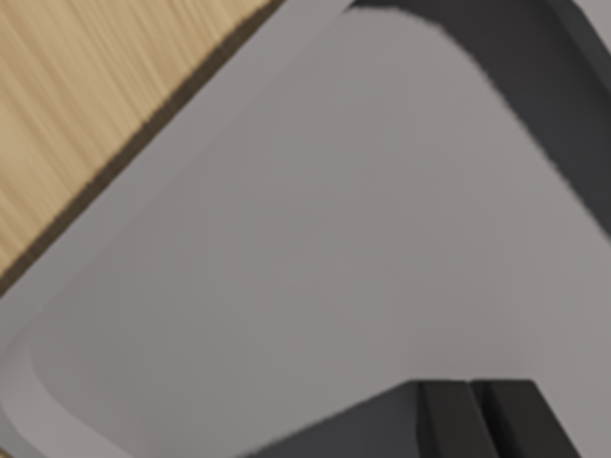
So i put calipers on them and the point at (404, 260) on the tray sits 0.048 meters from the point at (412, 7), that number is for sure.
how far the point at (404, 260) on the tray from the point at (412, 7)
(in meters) 0.048
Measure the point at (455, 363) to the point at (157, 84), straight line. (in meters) 0.087
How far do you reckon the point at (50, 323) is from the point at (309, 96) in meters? 0.078
